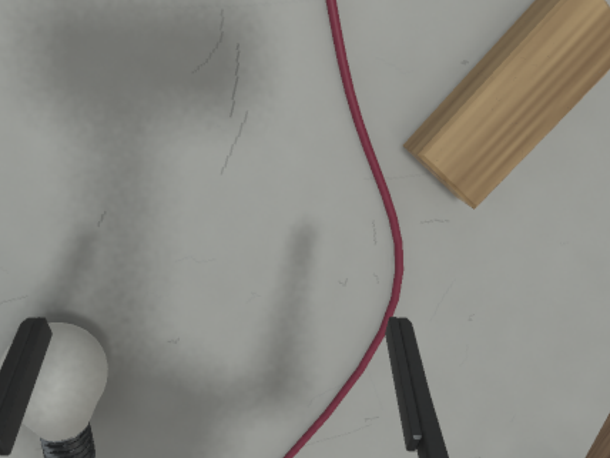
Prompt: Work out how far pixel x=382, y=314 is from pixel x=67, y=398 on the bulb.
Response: 11.6 cm

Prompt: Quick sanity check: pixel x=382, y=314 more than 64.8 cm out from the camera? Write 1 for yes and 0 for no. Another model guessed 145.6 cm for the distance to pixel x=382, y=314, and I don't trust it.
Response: 0

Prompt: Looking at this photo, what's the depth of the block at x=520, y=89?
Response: 17.4 cm

